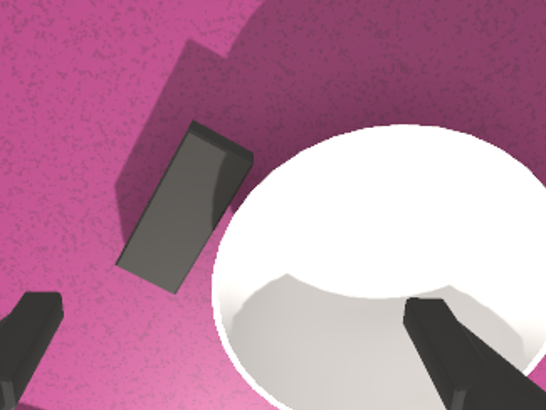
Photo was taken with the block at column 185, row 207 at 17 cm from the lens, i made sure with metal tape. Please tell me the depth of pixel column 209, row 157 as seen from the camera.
~16.4 cm.

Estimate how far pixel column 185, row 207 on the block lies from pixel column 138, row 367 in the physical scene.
~8.4 cm.

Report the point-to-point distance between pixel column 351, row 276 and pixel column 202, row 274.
~5.7 cm.

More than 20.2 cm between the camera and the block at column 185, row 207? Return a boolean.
False

